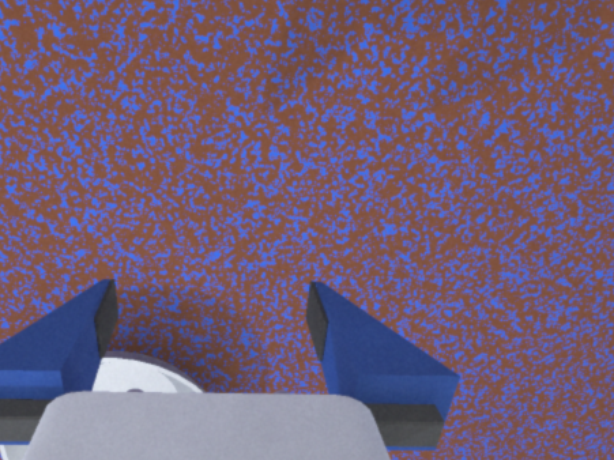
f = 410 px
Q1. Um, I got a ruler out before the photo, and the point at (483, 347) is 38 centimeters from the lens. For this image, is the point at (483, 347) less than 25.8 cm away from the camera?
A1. No

